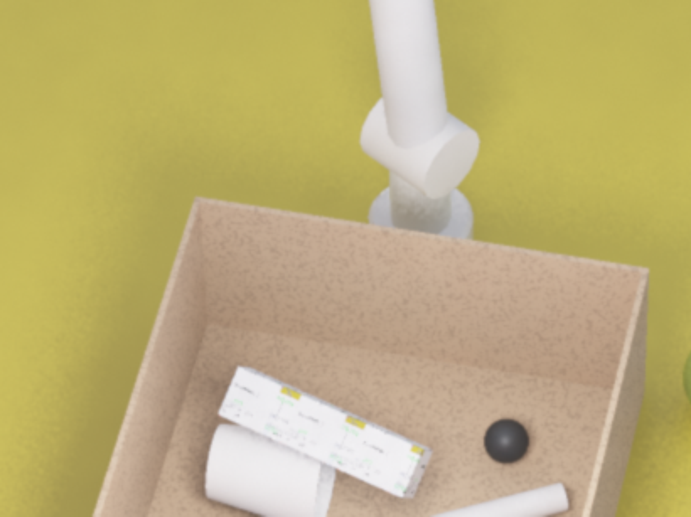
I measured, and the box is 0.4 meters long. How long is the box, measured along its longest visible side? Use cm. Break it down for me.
Real size = 40.0 cm (from the question)
No estimate is needed, so the answer is 40.0 cm.
